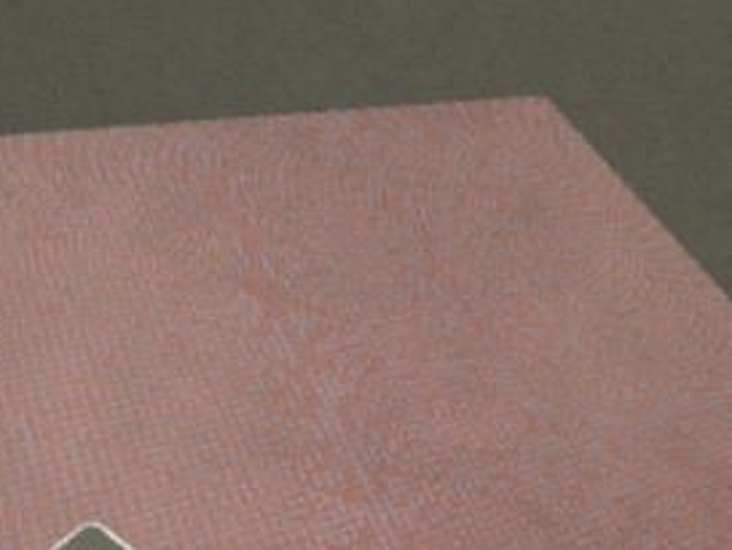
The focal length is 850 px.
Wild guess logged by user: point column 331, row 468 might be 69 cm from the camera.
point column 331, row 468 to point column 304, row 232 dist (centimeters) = 26
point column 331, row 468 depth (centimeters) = 63
